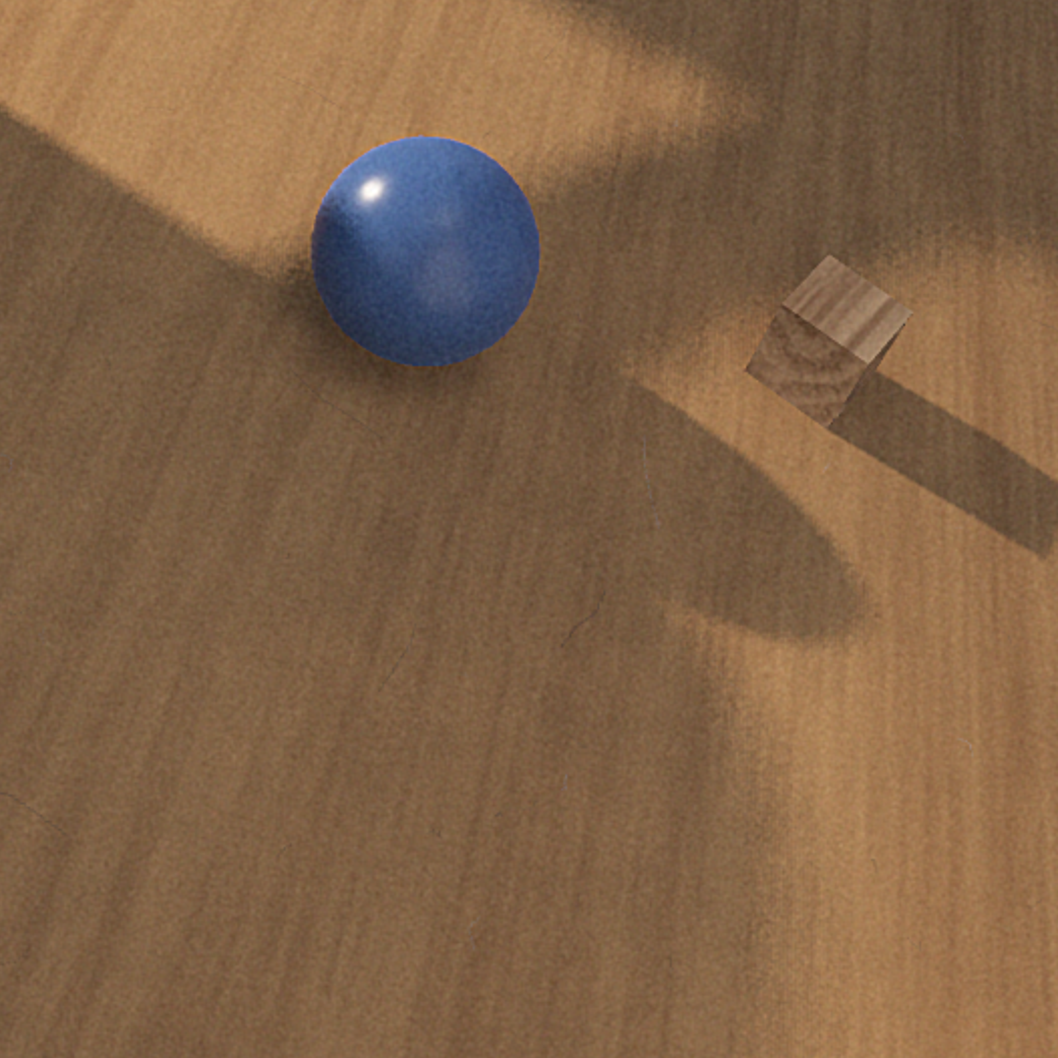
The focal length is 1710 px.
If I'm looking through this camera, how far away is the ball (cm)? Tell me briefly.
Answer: It's roughly 29.8 cm from the lens.
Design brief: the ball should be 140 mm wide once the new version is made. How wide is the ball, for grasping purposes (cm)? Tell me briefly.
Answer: roughly 4.1 cm
